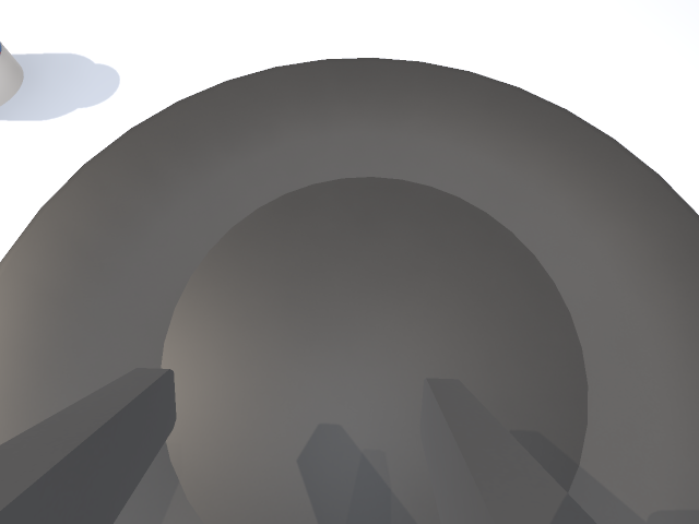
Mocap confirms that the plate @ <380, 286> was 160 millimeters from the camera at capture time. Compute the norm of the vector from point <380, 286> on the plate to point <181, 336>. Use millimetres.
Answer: It comes to 79 millimeters.
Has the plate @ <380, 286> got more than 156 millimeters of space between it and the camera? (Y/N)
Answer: Y
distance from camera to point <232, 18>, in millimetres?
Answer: That's 241 millimeters.
